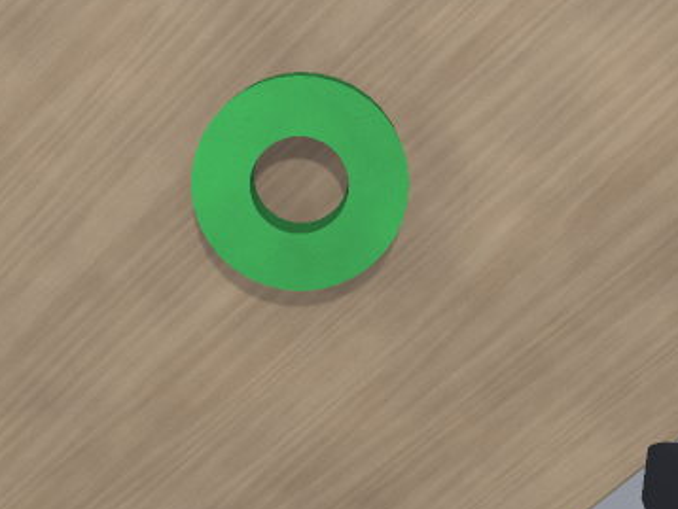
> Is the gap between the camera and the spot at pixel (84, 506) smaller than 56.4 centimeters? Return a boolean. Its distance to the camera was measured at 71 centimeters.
False
